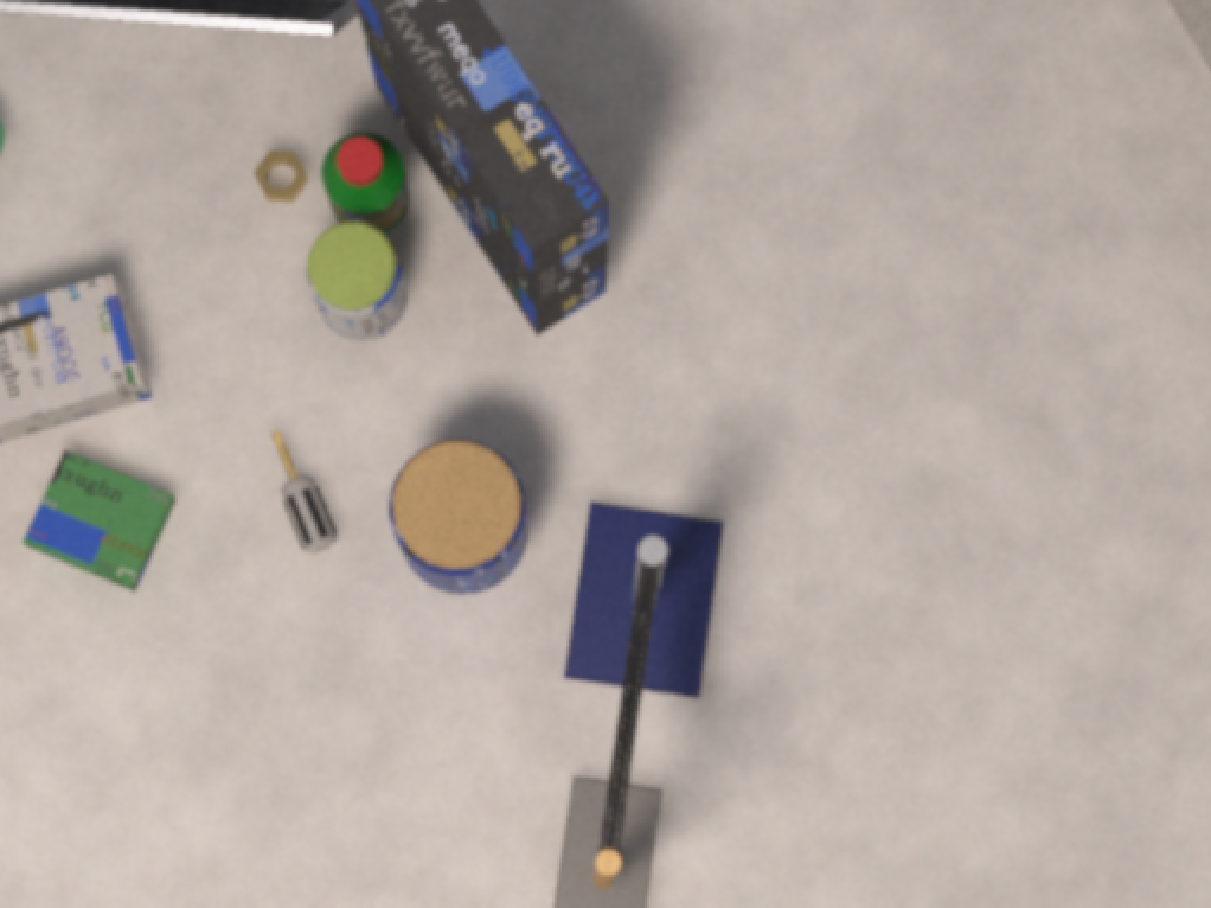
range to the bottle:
224 cm
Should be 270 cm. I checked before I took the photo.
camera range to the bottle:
270 cm
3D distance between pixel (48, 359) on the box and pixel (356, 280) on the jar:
26 cm
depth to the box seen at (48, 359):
272 cm
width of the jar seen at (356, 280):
7 cm
